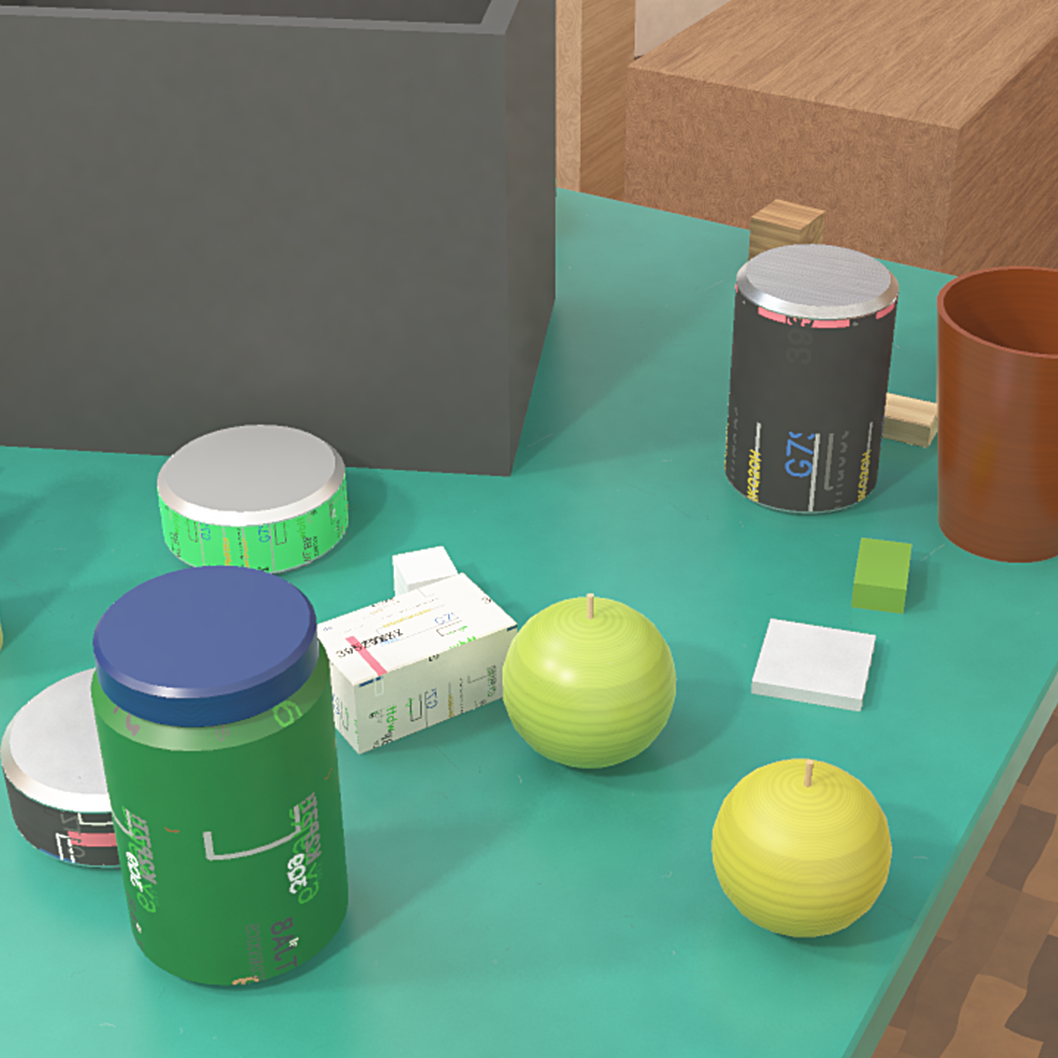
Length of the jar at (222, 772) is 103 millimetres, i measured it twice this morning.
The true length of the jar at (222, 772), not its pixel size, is 103 millimetres.
